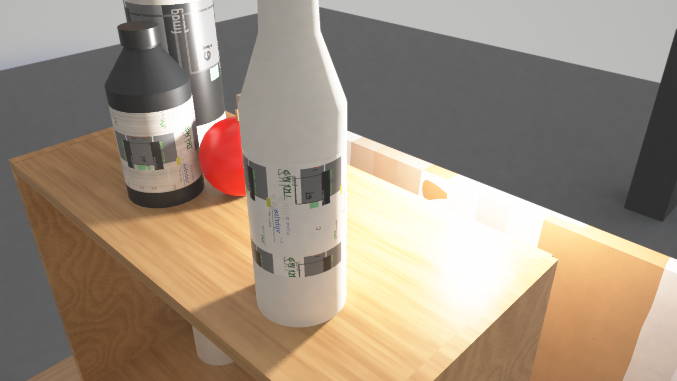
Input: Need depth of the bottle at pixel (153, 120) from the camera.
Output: ~44.3 centimeters
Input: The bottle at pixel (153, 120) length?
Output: ~15 centimeters
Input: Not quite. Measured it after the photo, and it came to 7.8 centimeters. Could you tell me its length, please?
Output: 7.8 centimeters
